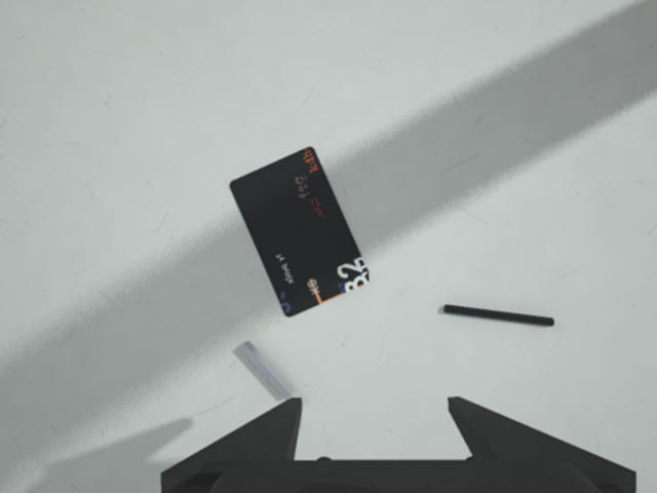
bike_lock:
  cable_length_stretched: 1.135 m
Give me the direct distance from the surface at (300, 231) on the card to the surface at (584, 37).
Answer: 0.196 m
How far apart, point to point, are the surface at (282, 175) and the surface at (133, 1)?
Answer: 0.138 m
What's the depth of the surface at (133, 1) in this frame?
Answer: 0.247 m
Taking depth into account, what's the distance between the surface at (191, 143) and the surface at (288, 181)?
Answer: 0.062 m
